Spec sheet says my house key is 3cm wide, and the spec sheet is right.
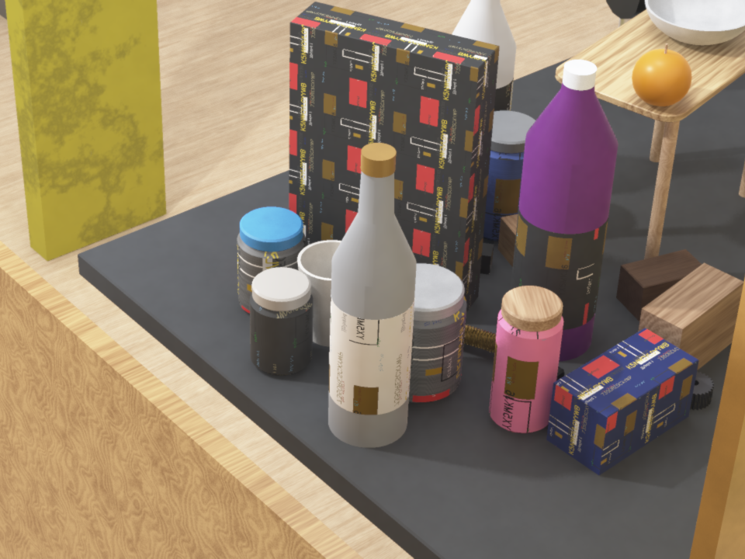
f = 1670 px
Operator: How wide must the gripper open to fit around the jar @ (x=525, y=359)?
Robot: about 6cm
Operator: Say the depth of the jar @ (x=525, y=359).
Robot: about 154cm
